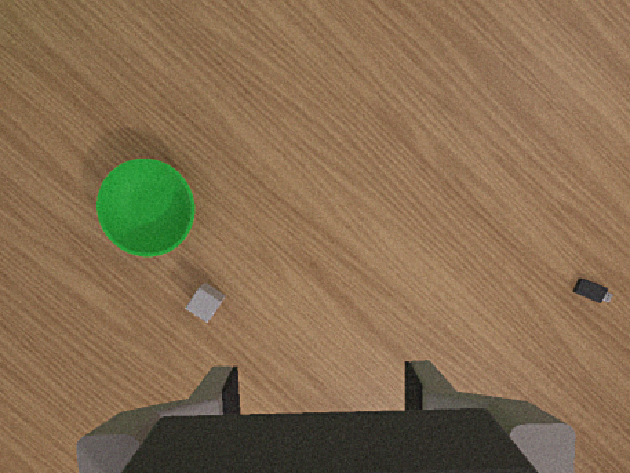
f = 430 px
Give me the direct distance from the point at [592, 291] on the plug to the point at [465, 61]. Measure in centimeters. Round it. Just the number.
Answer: 22
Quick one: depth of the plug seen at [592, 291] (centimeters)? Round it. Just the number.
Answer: 37
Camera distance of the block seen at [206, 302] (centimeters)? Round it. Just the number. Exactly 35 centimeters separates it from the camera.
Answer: 35
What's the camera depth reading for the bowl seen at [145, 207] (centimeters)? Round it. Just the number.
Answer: 36
